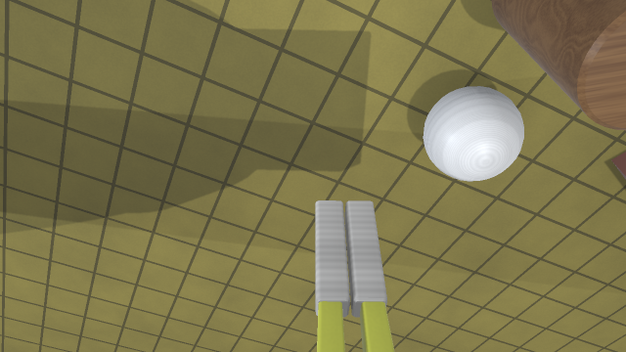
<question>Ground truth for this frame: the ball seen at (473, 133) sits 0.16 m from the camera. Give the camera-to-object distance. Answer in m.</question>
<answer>0.16 metres.</answer>
